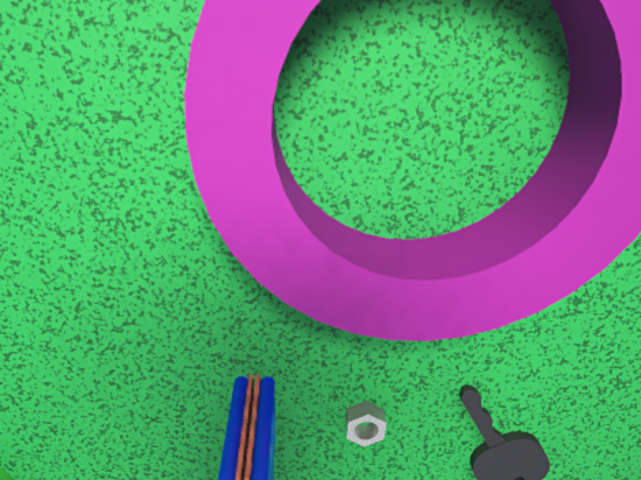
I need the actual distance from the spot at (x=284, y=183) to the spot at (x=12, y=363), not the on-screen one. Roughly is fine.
4 in.
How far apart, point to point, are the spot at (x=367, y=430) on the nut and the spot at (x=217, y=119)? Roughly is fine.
5 in.
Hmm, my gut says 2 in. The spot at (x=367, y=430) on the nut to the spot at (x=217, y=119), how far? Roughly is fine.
5 in.
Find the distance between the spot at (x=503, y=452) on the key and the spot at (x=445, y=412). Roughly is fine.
1 in.
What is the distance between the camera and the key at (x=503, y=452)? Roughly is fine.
8 in.
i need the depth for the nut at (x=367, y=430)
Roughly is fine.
7 in.
